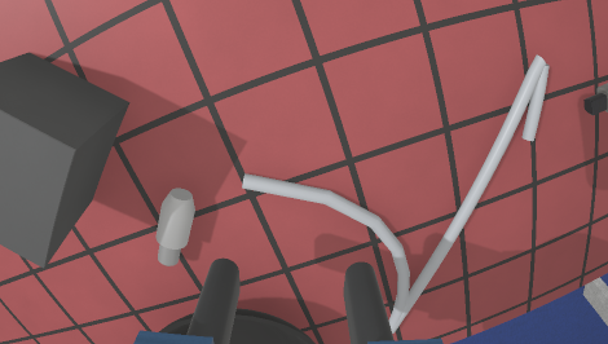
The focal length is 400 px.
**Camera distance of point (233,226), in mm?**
187 millimetres

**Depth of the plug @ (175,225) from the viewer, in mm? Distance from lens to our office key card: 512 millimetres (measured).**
166 millimetres

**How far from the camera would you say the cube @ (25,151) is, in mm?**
105 millimetres

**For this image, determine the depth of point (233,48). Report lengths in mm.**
152 millimetres

